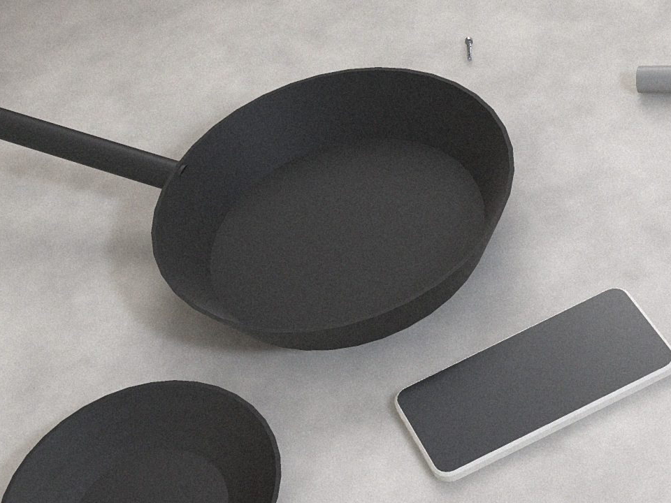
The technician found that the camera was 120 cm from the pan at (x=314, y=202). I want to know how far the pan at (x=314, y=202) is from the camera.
120 cm.

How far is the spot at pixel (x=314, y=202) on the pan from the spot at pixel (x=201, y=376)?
15.8 cm.

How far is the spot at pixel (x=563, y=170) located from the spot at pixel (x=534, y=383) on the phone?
19.1 cm.

